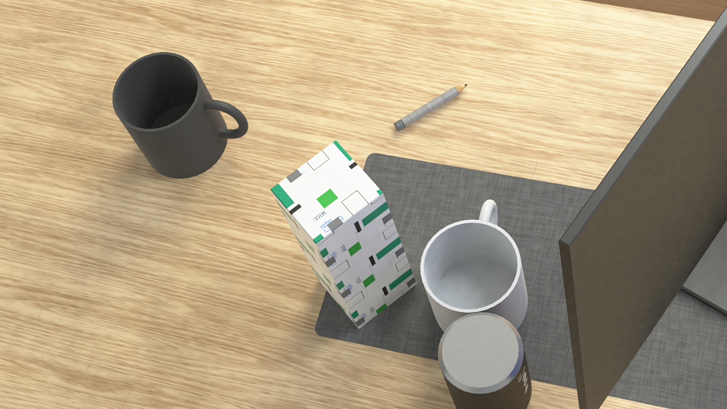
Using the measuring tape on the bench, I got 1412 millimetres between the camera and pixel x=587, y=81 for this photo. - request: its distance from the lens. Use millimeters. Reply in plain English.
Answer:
1412 millimetres.
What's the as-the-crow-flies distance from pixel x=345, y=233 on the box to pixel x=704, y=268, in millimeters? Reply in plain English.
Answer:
353 millimetres
